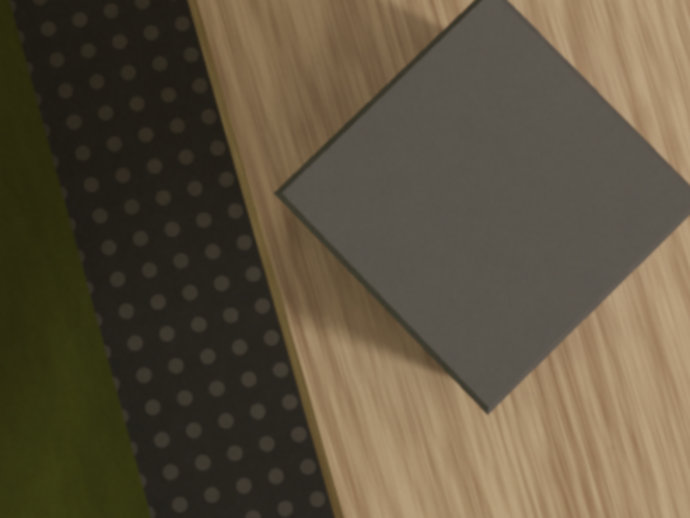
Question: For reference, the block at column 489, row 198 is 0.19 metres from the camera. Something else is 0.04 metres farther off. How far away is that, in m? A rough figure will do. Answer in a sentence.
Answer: Going by the figure you gave, it's 0.23 metres.

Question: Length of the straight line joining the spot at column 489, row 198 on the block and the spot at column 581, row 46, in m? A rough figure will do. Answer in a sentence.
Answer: I get 0.07 metres.

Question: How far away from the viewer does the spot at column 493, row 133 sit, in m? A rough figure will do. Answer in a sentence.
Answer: The camera is 0.19 metres from the spot at column 493, row 133.

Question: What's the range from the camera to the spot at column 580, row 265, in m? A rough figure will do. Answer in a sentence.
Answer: The camera is 0.19 metres from the spot at column 580, row 265.

